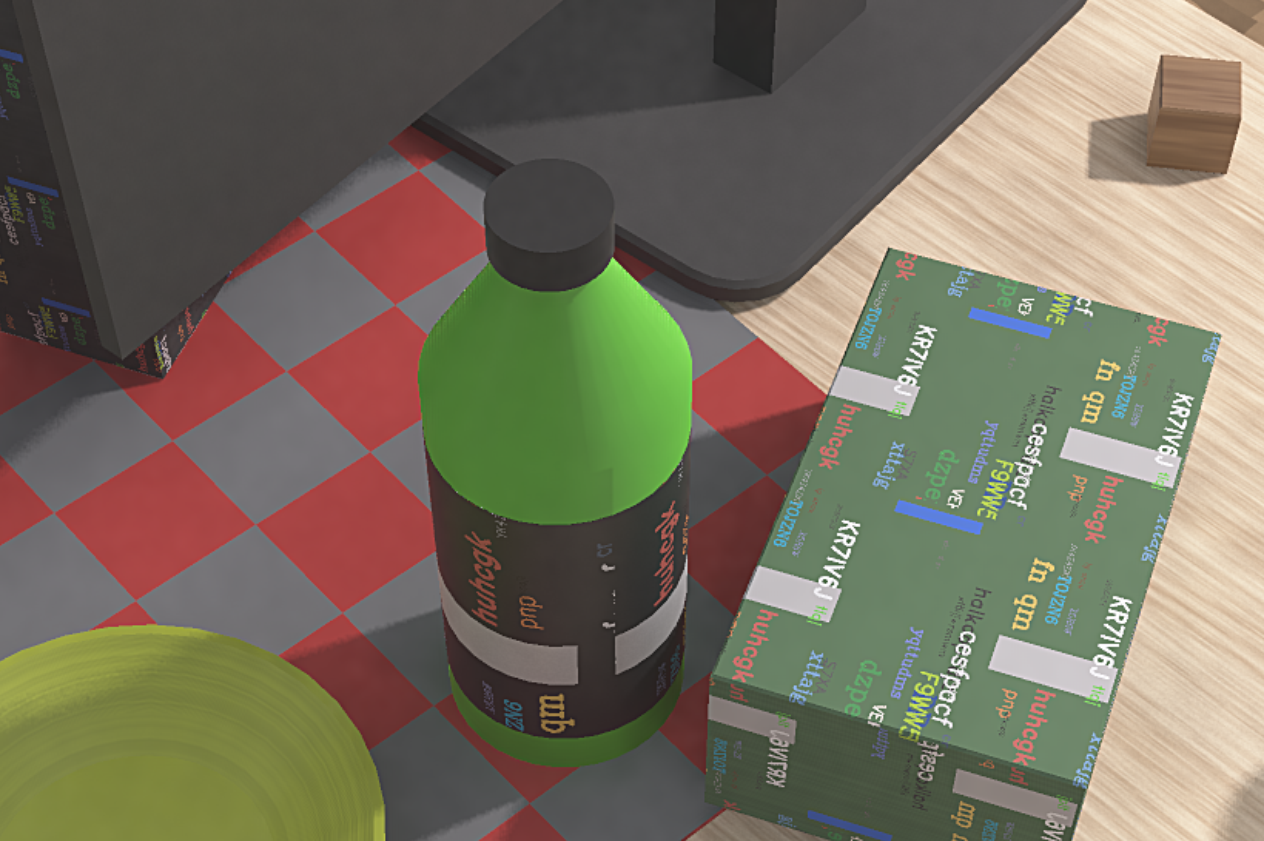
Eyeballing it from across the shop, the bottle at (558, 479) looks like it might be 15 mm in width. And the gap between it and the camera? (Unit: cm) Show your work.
Physical size ≈ 6.5 cm
Opposite edges: (427, 462), (689, 462)
Size in pixels = 689 - 427 = 262 px
Focal length ≈ 2500 px
Depth = focal length · physical size / size in pixels = 2500 · 6.5 / 262 = 62.0 cm
